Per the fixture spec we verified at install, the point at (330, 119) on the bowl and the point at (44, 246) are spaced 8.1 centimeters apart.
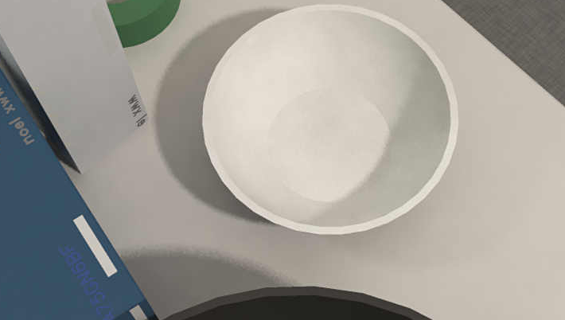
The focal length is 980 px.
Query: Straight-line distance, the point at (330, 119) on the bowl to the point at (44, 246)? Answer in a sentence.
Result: Measured in 3D, the distance from the point at (330, 119) on the bowl to the point at (44, 246) is 8.1 centimeters.
